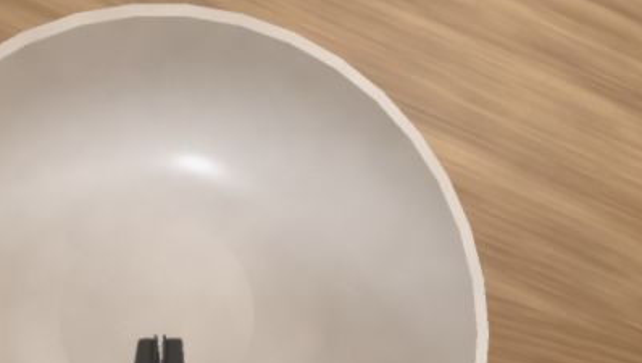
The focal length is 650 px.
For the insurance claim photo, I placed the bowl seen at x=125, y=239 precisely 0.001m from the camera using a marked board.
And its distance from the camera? It looks closer to 0.195m, so I'd double-check that 0.001m.
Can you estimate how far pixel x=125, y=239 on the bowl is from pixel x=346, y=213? 0.068m
